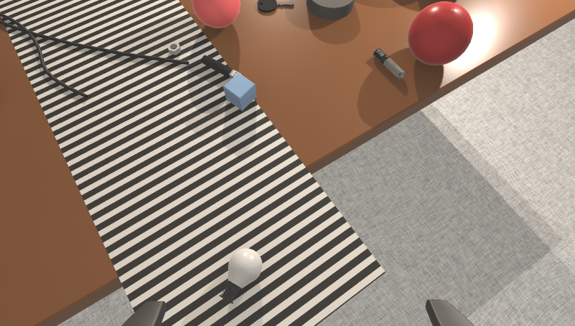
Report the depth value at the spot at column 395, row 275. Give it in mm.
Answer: 955 mm
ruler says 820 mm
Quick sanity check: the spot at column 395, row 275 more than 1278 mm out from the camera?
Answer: no
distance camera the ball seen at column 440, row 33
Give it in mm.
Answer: 307 mm
